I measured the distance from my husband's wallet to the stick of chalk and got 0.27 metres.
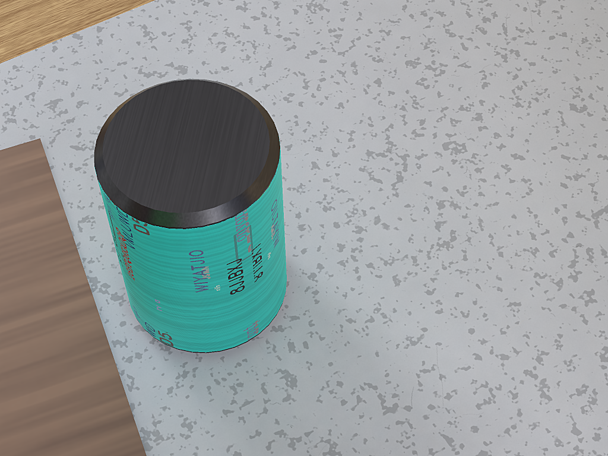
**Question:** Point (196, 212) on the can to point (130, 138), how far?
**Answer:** Around 0.045 metres

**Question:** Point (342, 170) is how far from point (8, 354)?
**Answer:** Around 0.184 metres

